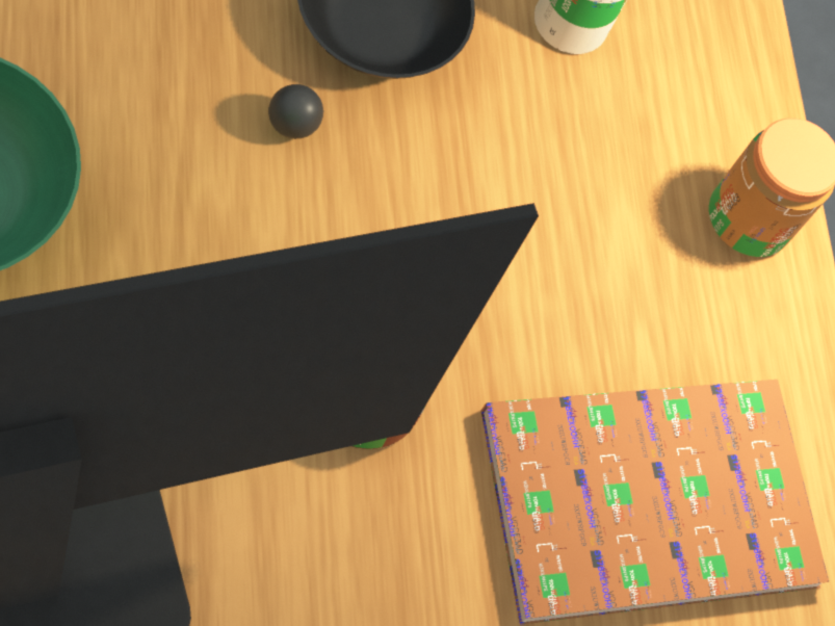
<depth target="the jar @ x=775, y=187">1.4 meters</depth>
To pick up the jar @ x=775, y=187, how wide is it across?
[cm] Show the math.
Distance = 140.0 cm, as given
Opposite edges: (739, 156), (810, 218)
Apparent size = √((810 − 739)² + (218 − 156)²) = 94 px
Focal length ≈ 1850 px
Actual size = distance × apparent size / focal length = 140.0 × 94 / 1850 = 7.1 cm
